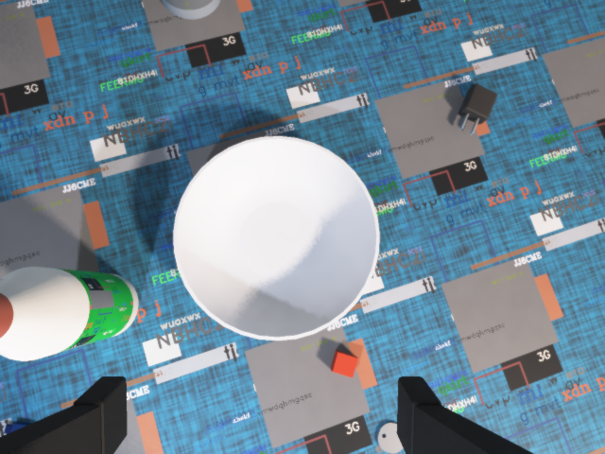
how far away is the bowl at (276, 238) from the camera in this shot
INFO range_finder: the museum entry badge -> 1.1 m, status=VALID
0.409 m
